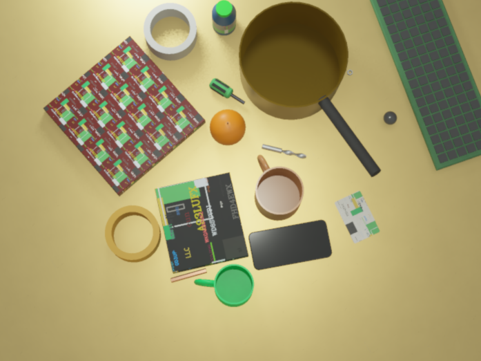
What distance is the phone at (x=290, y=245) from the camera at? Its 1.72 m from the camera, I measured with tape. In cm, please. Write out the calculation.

Depth = 172.0 cm (as stated)
Answer: 172.0 cm
